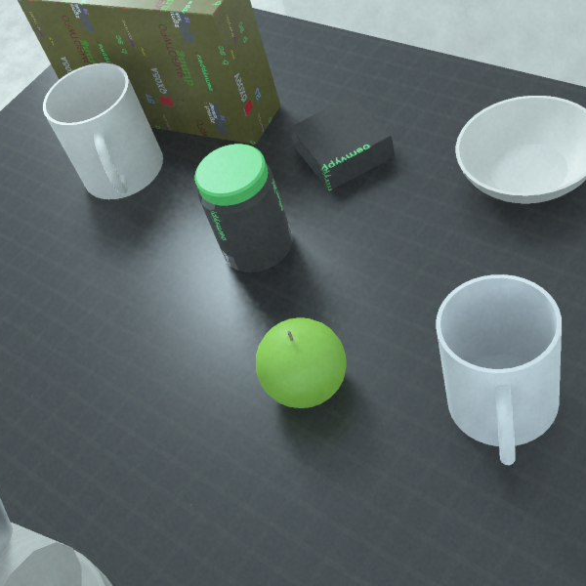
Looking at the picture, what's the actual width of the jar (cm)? 6.5cm
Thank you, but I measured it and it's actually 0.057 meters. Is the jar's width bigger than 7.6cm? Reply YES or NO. NO
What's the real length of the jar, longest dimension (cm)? 10.3cm
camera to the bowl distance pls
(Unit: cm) 70.8cm
